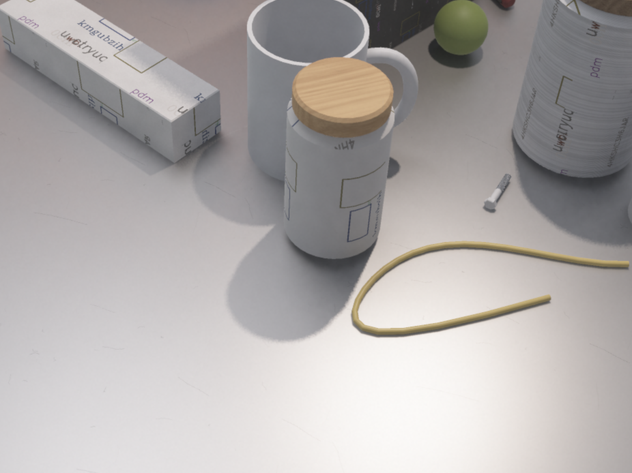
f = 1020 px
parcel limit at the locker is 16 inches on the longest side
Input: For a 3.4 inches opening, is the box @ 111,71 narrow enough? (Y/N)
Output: Y
